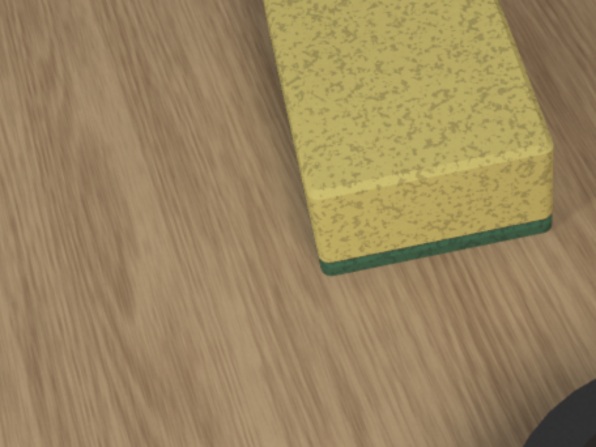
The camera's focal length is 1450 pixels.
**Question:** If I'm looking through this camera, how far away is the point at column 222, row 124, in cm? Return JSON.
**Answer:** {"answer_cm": 50.2}

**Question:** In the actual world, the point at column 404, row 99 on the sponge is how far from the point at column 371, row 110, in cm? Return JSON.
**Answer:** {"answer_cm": 1.1}

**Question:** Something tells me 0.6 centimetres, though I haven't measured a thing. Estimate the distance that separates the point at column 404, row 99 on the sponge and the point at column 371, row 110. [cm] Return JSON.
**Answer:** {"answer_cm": 1.1}

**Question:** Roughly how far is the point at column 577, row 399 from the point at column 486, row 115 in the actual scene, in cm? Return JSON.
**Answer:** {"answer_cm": 10.9}

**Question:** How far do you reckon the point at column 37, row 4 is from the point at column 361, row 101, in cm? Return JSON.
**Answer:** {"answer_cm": 16.9}

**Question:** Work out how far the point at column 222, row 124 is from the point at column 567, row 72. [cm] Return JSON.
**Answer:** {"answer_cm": 12}

